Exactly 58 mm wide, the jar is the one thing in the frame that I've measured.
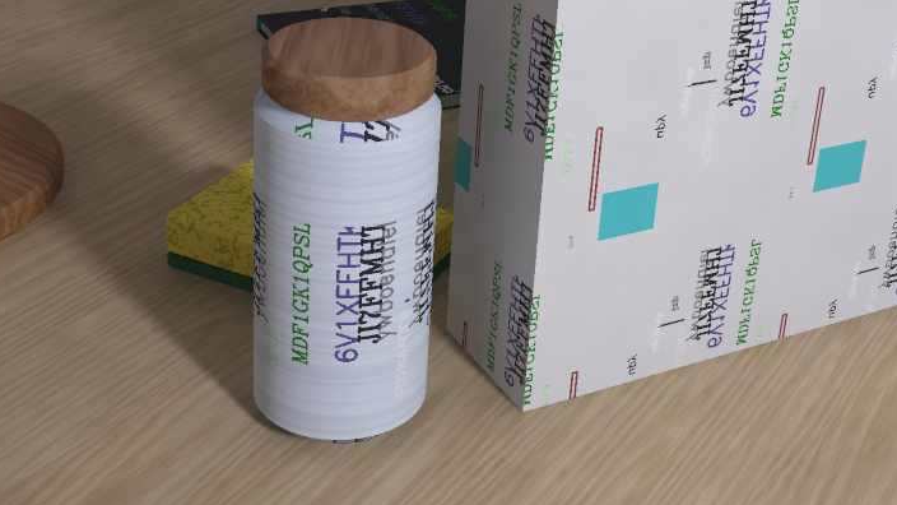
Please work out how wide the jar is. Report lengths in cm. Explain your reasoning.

Real size: about 5.8 cm, as given
No estimate is needed, so the answer is 5.8 cm.
